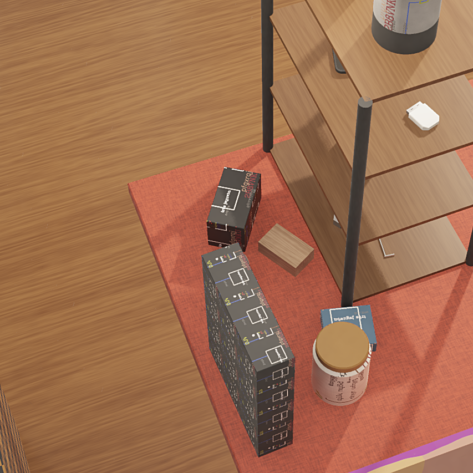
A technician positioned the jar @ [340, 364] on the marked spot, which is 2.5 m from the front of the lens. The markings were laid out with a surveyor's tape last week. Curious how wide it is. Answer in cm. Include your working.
Depth = 250.0 cm (as stated)
Edges: (312, 361), (368, 365)
Span in pixels = √((368 − 312)² + (365 − 361)²) = 56 px
Focal length ≈ 1280 px
Actual span = depth × span in pixels / focal length = 250.0 × 56 / 1280 = 10.9 cm
